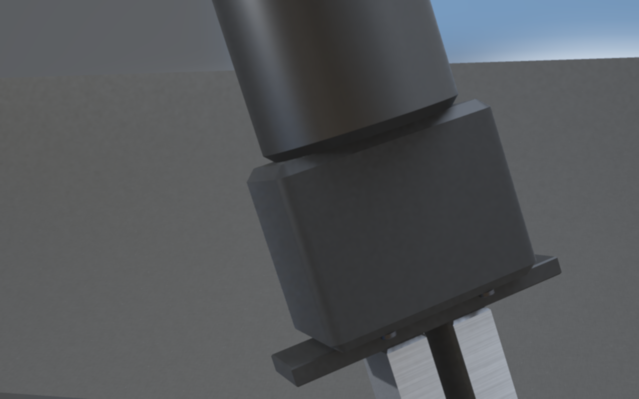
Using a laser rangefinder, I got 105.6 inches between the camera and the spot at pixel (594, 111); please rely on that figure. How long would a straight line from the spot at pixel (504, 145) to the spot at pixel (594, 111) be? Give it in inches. About 16.6 inches
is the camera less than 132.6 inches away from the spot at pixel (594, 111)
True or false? True
